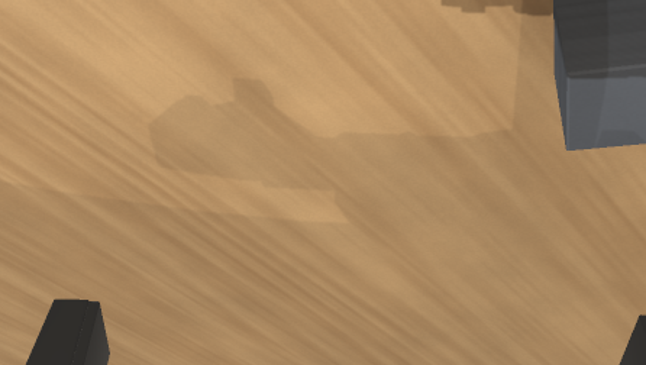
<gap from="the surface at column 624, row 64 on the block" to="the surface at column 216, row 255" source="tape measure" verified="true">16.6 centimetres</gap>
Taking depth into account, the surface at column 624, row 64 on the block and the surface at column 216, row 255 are 16.6 centimetres apart.
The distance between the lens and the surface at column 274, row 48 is 22.1 centimetres.
